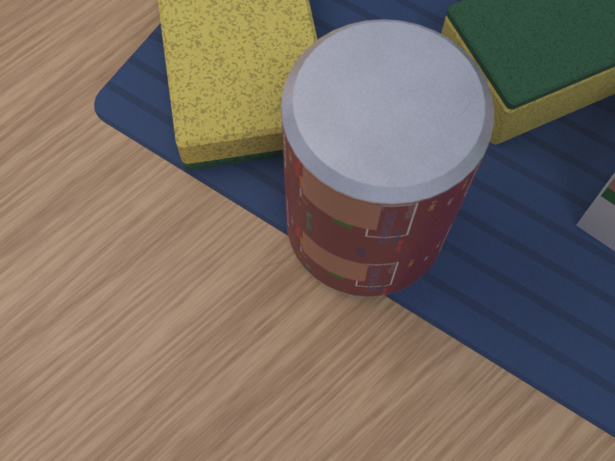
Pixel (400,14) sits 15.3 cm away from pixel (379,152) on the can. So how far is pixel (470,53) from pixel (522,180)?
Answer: 5.6 cm
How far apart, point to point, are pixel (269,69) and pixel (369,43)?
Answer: 8.7 cm
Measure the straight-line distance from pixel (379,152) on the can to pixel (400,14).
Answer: 15.3 cm
